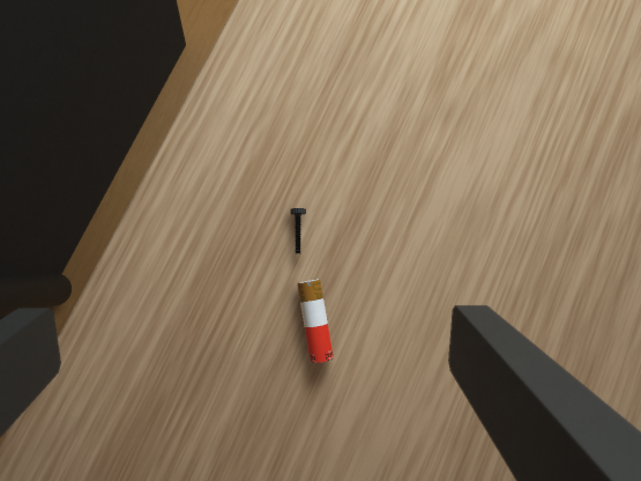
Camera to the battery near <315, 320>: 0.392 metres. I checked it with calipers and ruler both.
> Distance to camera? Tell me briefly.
The distance from the camera to the battery near <315, 320> is 0.392 metres.
